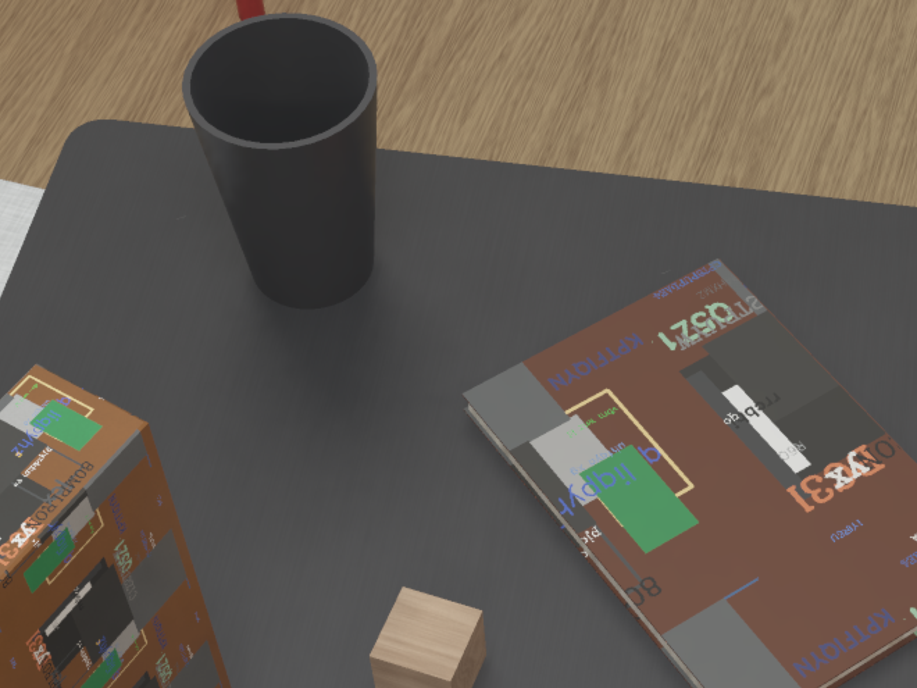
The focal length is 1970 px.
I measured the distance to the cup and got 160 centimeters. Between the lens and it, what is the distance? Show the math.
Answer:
Distance from the camera: about 160.0 cm (from the question)
No estimate is needed, so the answer is 160.0 cm.
